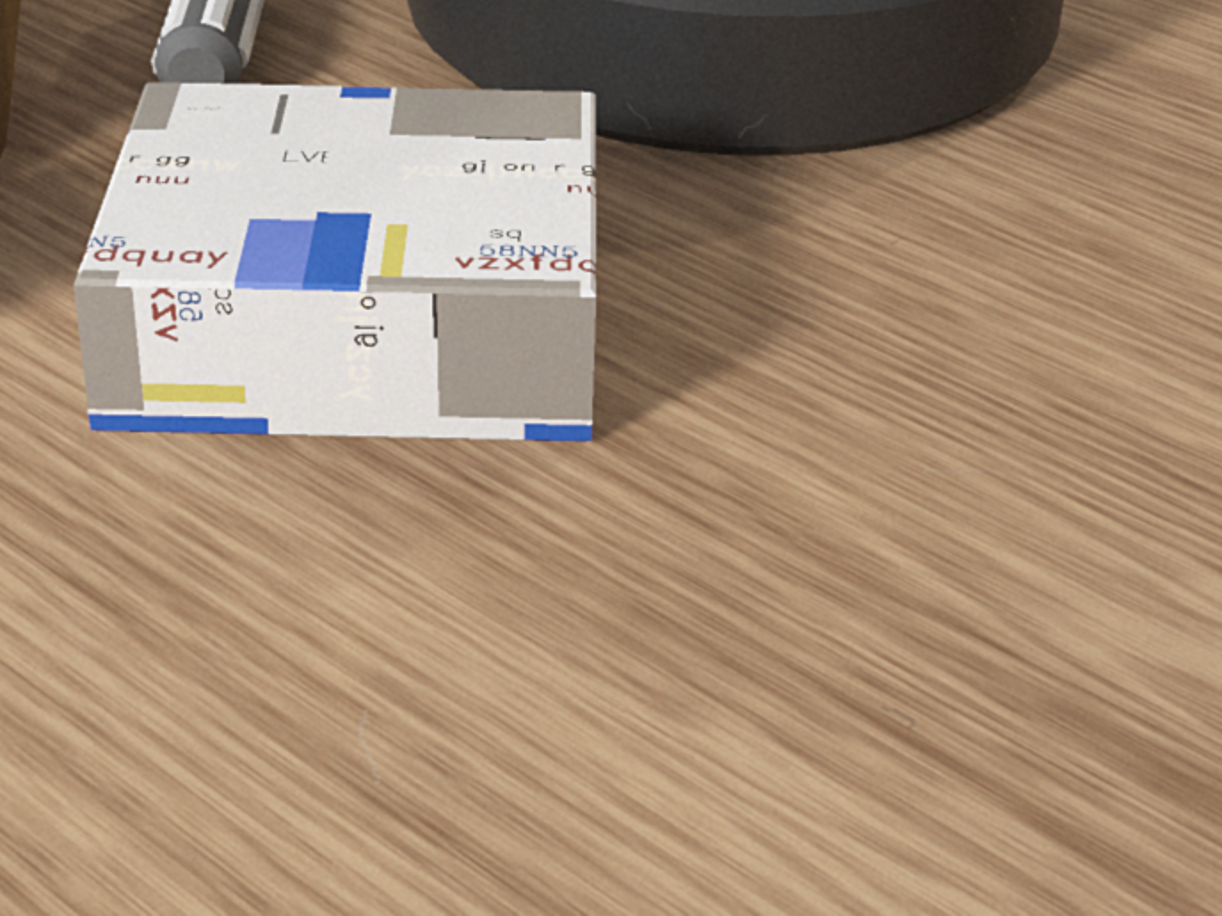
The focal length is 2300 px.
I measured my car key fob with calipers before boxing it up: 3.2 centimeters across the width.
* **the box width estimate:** 7.8 centimeters
